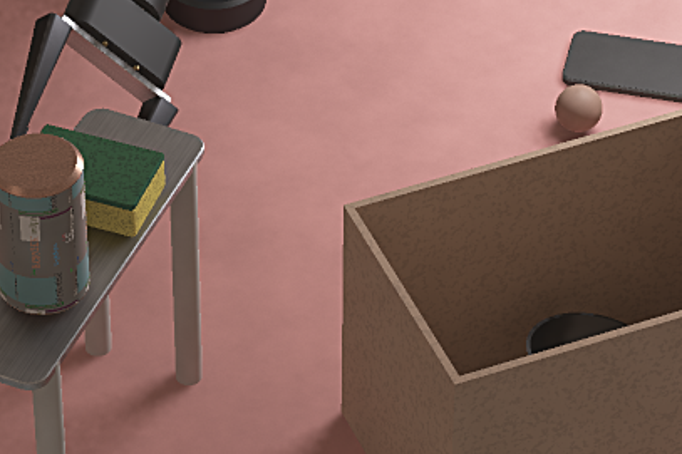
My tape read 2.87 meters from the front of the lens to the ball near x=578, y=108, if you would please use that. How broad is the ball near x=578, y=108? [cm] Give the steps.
Distance = 287.0 cm (your figure)
Endpoints: (562, 125), (594, 93)
Size in pixels = sqrt((594 - 562)^2 + (125 - 93)^2) = 45 px
Focal length ≈ 3720 px
Actual size = distance * size in pixels / focal length = 287.0 * 45 / 3720 = 3.5 cm
